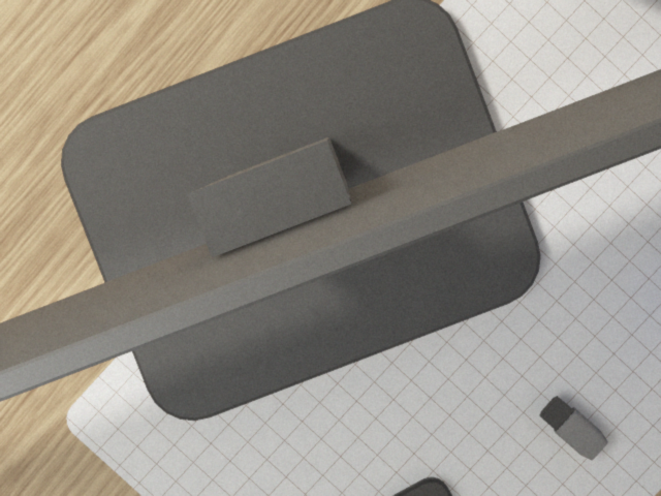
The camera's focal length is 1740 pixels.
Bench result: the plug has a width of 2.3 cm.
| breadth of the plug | 2.3 cm. |
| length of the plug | 5.1 cm. |
